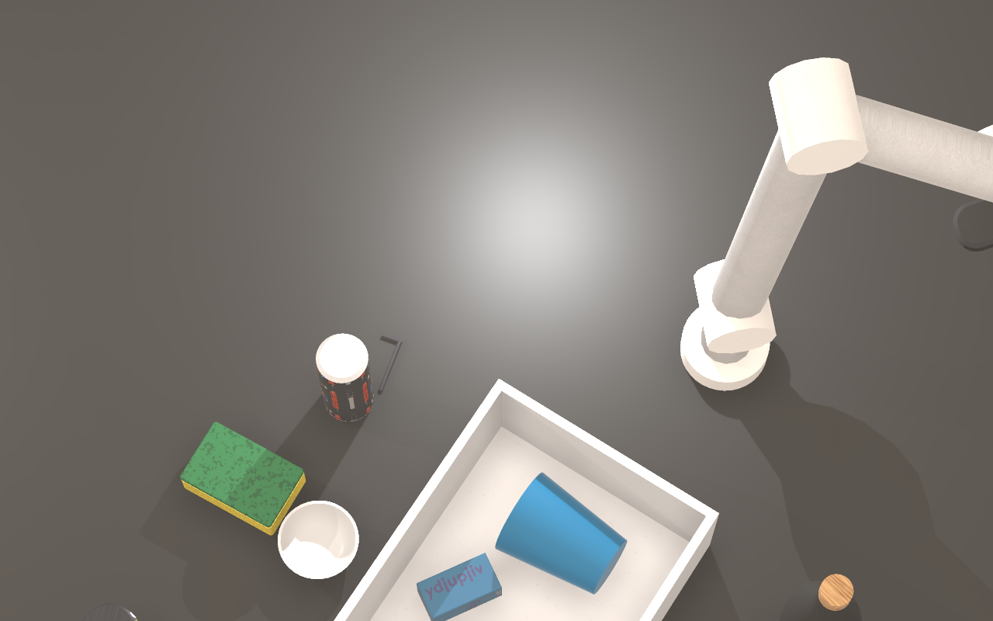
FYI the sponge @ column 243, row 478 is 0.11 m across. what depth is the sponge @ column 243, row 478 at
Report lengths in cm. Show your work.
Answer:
True size = 11.0 cm (as stated)
Opposite edges: (225, 510), (260, 446)
Size in pixels = √((260 - 225)² + (510 - 446)²) = 73 px
Focal length ≈ 2530 px
Depth = focal length · true size / size in pixels = 2530 · 11.0 / 73 = 381.2 cm
